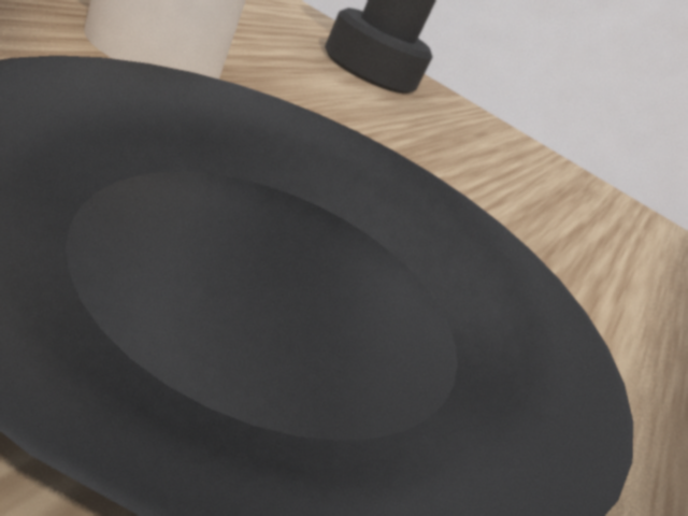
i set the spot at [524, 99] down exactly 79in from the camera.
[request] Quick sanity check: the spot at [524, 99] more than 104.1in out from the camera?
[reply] no
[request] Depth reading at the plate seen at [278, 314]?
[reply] ~6.2in
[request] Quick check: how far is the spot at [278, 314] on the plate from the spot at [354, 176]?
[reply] ~3.4in
